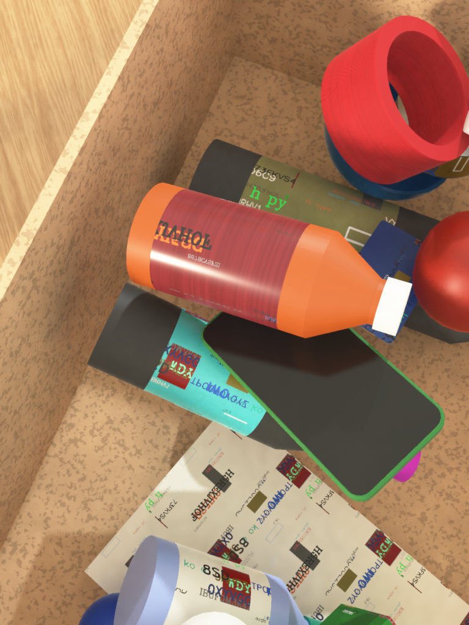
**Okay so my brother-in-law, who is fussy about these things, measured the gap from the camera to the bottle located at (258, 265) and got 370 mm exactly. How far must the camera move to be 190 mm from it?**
180 mm

